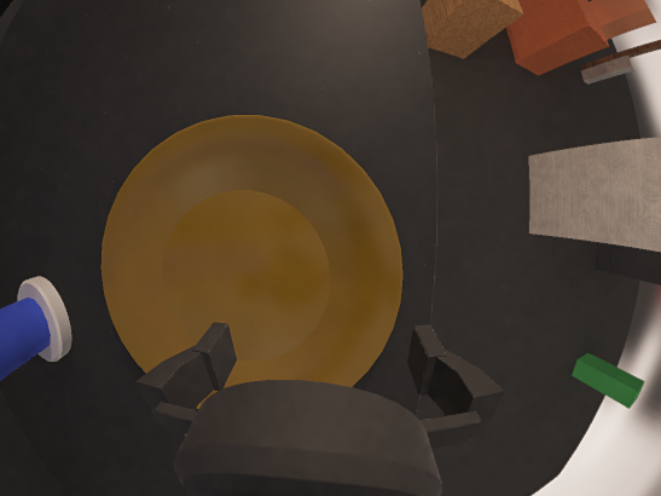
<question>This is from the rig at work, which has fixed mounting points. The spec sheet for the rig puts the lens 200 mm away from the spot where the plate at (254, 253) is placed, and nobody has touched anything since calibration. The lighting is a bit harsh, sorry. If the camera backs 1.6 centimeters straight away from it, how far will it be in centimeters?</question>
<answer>21.6 centimeters</answer>
